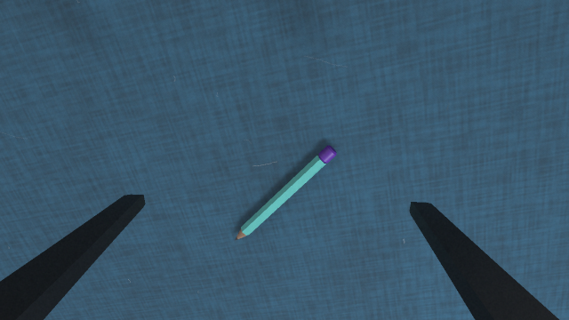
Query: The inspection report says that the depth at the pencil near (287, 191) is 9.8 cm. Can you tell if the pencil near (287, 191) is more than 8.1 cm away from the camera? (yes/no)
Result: Yes
